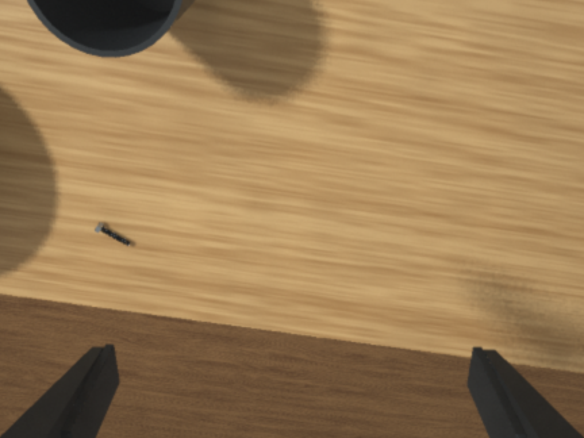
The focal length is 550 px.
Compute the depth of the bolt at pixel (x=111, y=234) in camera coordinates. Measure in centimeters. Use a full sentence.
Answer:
The bolt at pixel (x=111, y=234) has a depth from the camera of 41.3 cm.
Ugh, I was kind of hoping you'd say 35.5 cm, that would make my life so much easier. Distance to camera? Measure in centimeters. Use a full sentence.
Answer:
The camera sees the bolt at pixel (x=111, y=234) at a depth of 41.3 cm.
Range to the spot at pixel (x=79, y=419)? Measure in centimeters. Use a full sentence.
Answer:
In camera coordinates, the spot at pixel (x=79, y=419) has a depth of 10.9 cm.
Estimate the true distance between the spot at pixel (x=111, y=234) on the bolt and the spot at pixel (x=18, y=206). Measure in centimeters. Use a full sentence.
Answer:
Measured in 3D, the distance from the spot at pixel (x=111, y=234) on the bolt to the spot at pixel (x=18, y=206) is 7.2 cm.
